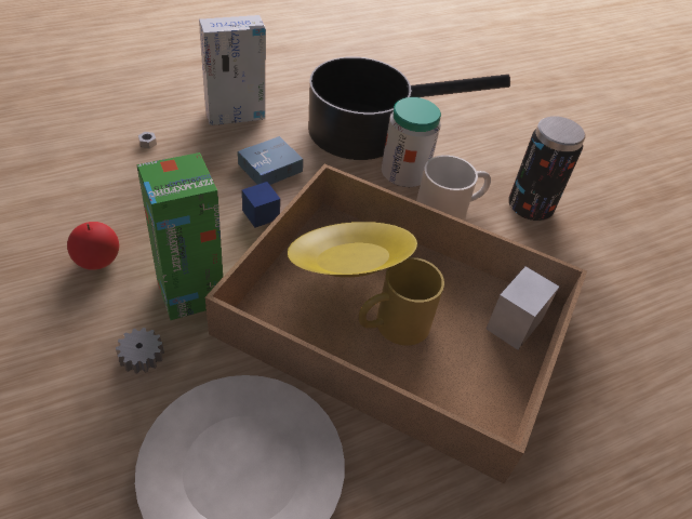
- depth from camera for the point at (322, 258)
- Approximately 86.4 cm
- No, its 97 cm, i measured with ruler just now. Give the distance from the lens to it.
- 97 cm
